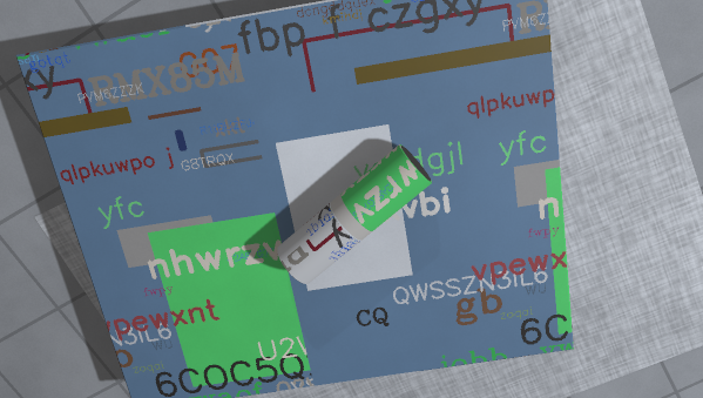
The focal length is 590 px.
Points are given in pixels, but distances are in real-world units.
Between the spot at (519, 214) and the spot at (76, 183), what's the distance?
19.5 cm
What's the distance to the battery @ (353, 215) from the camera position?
Depth: 24.3 cm.
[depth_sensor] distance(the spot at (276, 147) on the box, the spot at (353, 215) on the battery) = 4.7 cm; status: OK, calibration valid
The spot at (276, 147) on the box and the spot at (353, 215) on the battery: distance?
You said it's 4.7 cm.
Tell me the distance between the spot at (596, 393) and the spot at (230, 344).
It comes to 20.5 cm.
